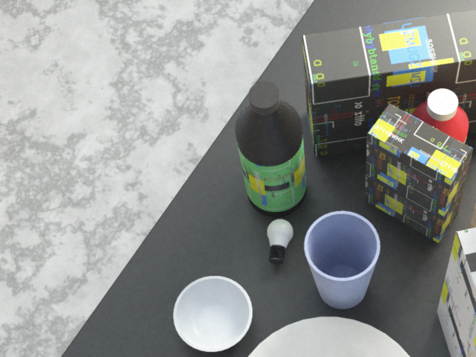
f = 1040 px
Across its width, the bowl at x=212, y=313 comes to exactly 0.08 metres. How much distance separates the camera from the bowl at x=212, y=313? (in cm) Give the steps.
Real span ≈ 8.0 cm (given)
Opposite edges: (174, 313), (251, 313)
Span in the image = 251 - 174 = 77 px
Depth = focal length * real span / span in the image = 1040 * 8.0 / 77 = 108.1 cm
